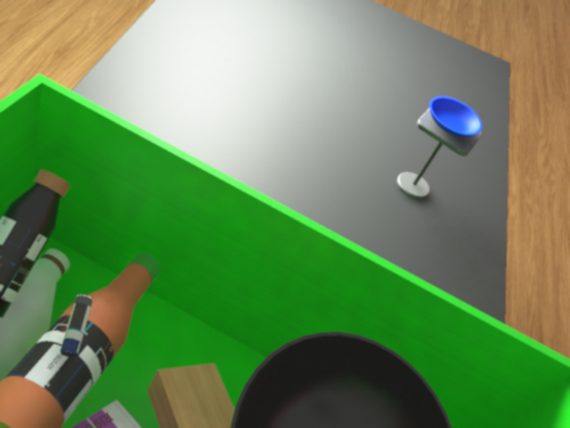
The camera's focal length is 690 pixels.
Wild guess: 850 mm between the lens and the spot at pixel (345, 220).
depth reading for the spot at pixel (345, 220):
1012 mm
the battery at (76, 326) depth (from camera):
561 mm
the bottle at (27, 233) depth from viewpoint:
612 mm
